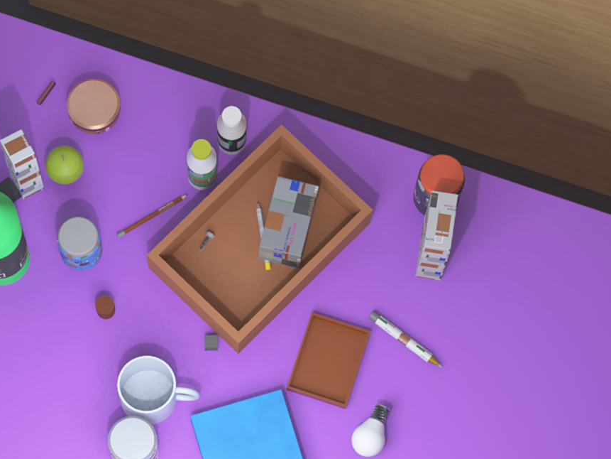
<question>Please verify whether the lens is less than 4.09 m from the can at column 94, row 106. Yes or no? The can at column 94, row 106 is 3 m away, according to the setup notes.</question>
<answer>Yes.</answer>
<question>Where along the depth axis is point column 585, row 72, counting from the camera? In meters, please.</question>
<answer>3.2</answer>
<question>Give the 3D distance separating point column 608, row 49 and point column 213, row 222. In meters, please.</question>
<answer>0.57</answer>
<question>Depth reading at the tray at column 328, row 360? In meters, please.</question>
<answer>2.95</answer>
